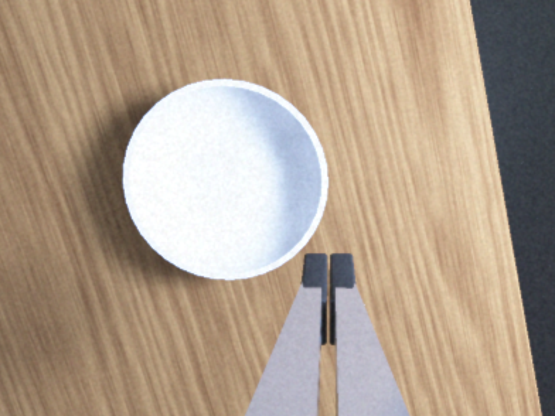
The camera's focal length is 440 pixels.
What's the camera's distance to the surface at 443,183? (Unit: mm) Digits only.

261

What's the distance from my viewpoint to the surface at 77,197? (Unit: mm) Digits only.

267

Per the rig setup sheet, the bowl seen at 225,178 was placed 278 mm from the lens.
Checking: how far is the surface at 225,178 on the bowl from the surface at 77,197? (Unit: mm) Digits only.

90

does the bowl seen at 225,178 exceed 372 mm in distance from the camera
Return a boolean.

false

